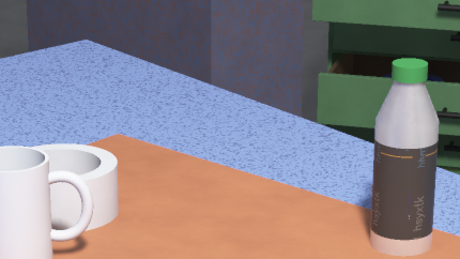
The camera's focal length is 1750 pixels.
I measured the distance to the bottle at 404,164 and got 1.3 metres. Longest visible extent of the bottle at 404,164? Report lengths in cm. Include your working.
Distance = 130.0 cm (given)
Edge pixels: (400, 255), (410, 57)
Apparent size = √((410 − 400)² + (255 − 57)²) = 198 px
True size = distance × apparent size ÷ focal length = 130.0 × 198 ÷ 1750 = 14.7 cm
